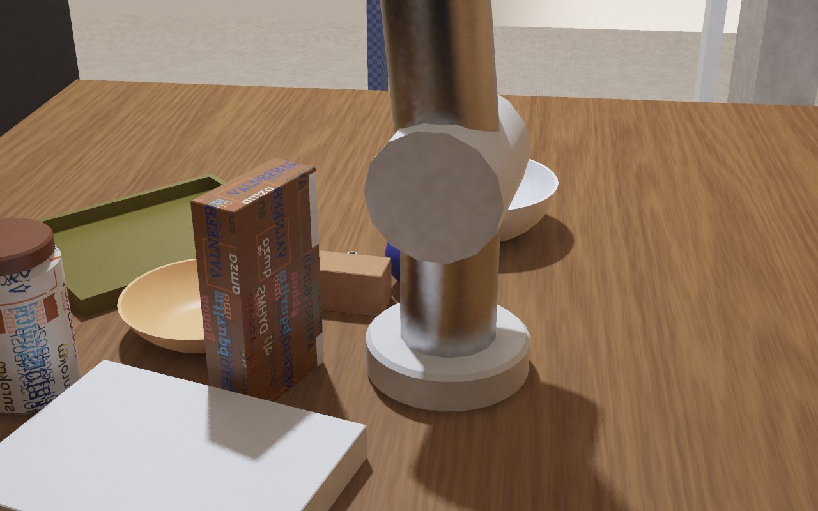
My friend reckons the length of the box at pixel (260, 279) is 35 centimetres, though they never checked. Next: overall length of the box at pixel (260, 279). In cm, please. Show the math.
Depth: about 79.9 cm
Edges: (252, 169), (262, 399)
Size in pixels = sqrt((262 - 252)^2 + (399 - 169)^2) = 230 px
Focal length: about 1050 px
True size = depth * size in pixels / focal length = 79.9 * 230 / 1050 = 17.5 cm
